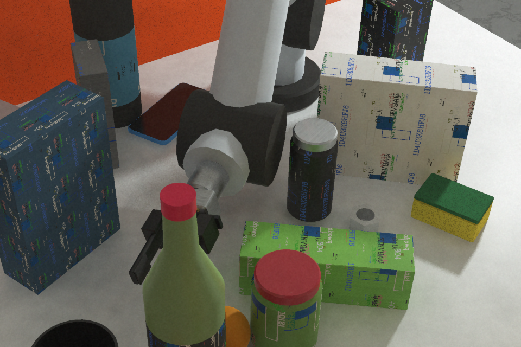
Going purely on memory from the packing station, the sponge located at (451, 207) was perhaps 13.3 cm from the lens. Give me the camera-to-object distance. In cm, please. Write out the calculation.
Real span ≈ 9.9 cm
Edge pixels: (416, 193), (486, 221)
Span in the image = √((486 - 416)² + (221 - 193)²) = 75 px
Focal length ≈ 800 px
Distance = focal length · real span / span in the image = 800 · 9.9 / 75 = 105.6 cm
